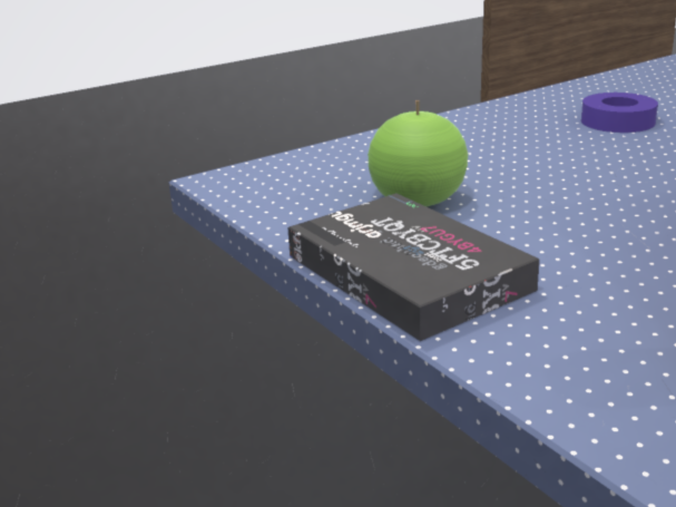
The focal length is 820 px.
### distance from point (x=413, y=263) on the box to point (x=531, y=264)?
6.6 cm.

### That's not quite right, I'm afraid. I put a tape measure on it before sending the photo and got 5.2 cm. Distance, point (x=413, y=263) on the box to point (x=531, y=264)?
5.2 cm.

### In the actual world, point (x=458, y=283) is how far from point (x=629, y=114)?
28.4 cm.

